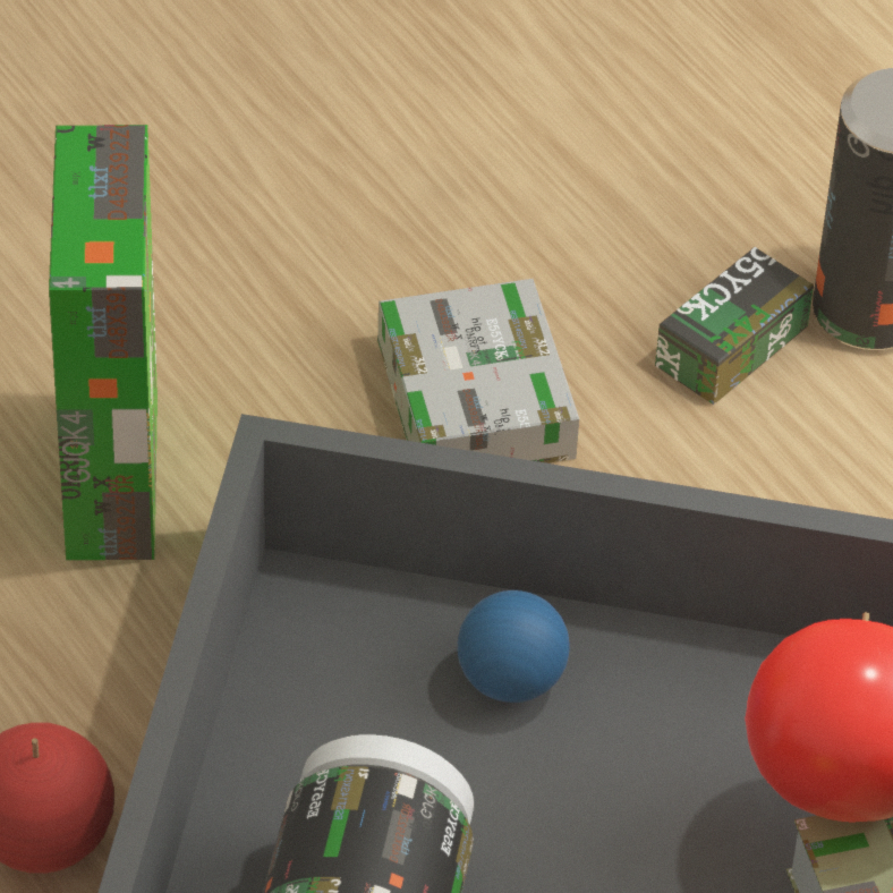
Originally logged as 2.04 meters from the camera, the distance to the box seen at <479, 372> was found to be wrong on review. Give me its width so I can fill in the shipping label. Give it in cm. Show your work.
Depth ≈ 181.0 cm
Edges: (392, 392), (561, 367)
Size in the image = sqrt((561 - 392)^2 + (392 - 367)^2) = 171 px
Focal length ≈ 4050 px
Physical size = depth * size in the image / focal length = 181.0 * 171 / 4050 = 7.6 cm
